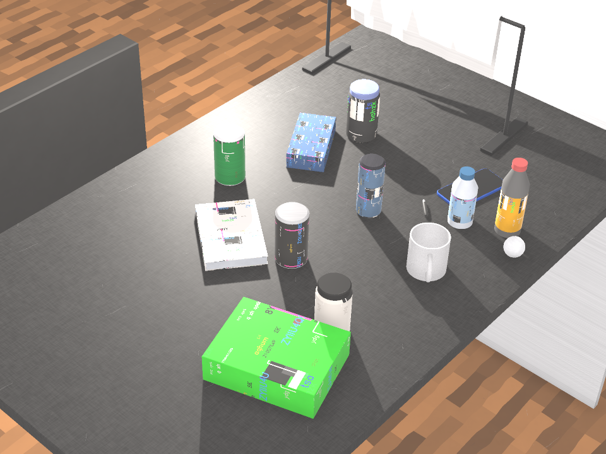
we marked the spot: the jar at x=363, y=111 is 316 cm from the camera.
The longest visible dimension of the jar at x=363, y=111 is 18 cm.
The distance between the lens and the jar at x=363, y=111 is 316 cm.
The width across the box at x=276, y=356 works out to 29 cm.
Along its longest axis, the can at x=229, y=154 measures 17 cm.
